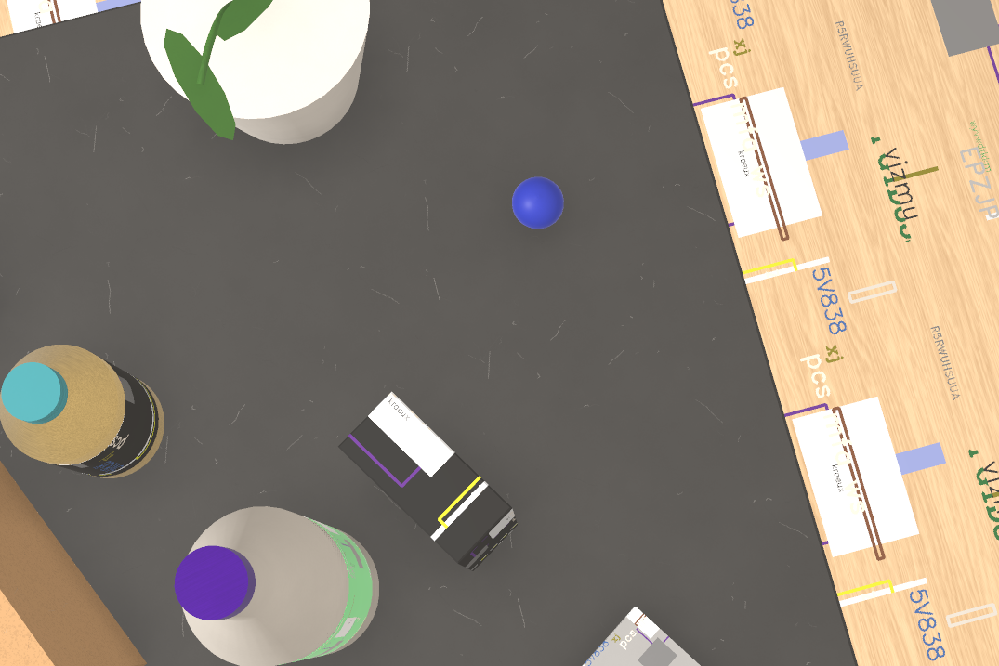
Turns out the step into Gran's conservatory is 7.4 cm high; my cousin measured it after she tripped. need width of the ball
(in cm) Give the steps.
Distance from the camera ~ 96.7 cm
Opposite edges: (512, 202), (563, 202)
Size in pixels = 563 - 512 = 51 px
Focal length ~ 1630 px
Actual size = distance from the camera * size in pixels / focal length = 96.7 * 51 / 1630 = 3.0 cm
